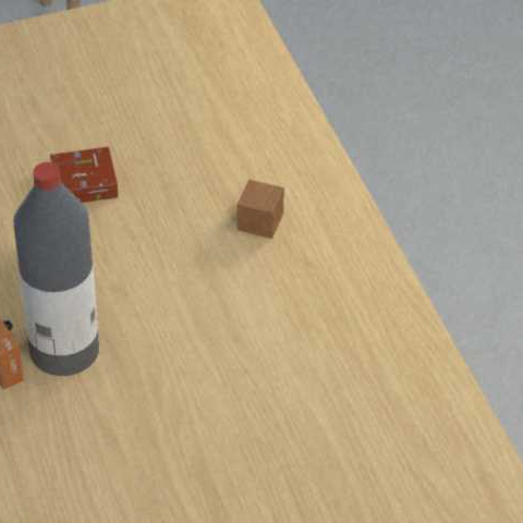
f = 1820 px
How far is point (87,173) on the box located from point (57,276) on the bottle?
approx. 0.37 m
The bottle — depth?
approx. 2.12 m
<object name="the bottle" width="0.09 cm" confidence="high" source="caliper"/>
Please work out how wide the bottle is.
I think there's been a mix-up: it looks like 0.09 m, not 0.09 cm.
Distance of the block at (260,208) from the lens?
approx. 2.39 m
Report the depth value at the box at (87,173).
approx. 2.46 m
